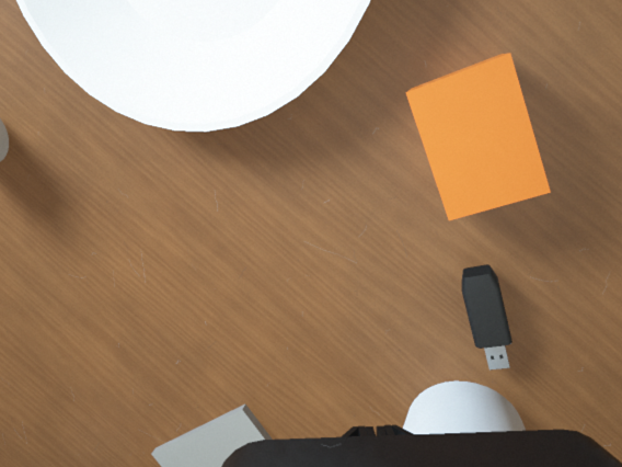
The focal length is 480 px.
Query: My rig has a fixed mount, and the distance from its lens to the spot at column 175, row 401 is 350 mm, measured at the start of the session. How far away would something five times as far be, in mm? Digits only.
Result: 1750
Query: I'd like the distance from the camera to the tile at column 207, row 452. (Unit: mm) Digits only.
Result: 350
